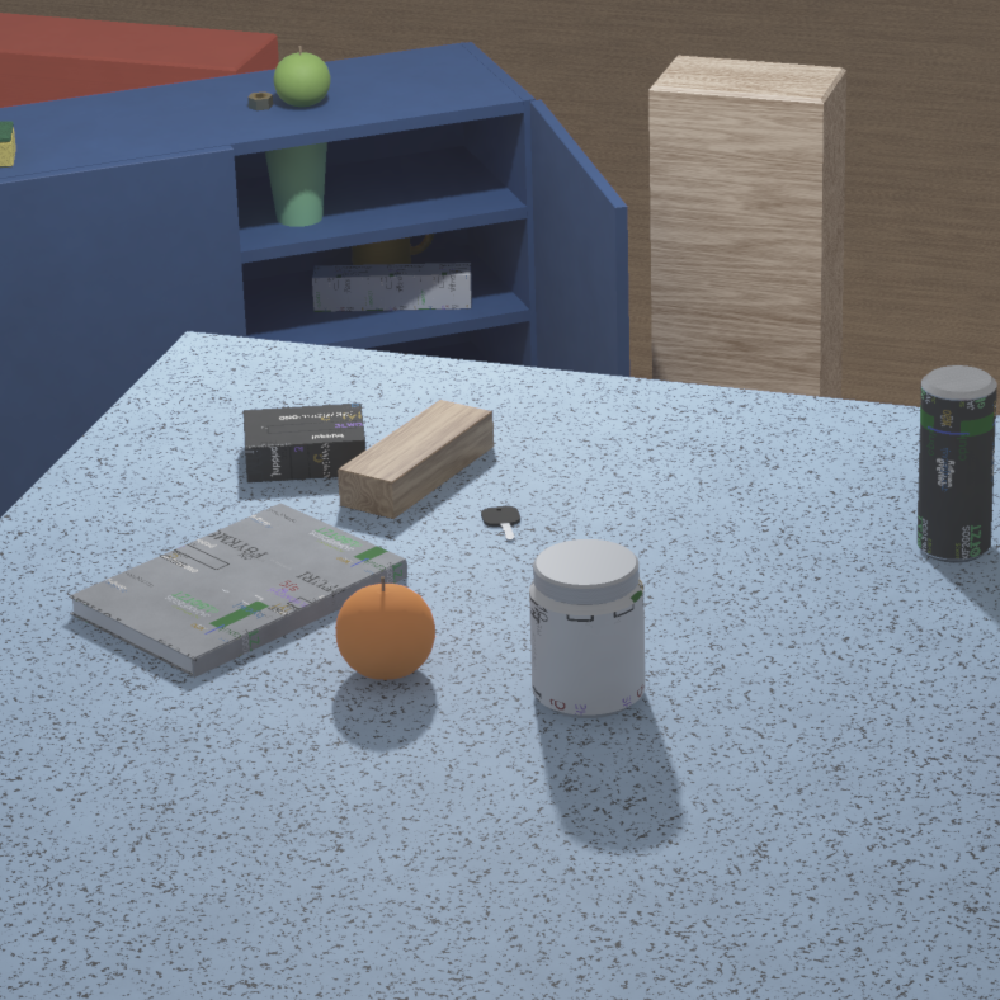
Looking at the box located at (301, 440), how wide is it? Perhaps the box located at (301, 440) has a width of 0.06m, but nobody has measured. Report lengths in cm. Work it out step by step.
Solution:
Depth ≈ 257.9 cm
Edges: (245, 446), (365, 438)
Apparent size = √((365 - 245)² + (446 - 438)²) = 120 px
Focal length ≈ 3420 px
True size = depth · apparent size / focal length = 257.9 · 120 / 3420 = 9.0 cm
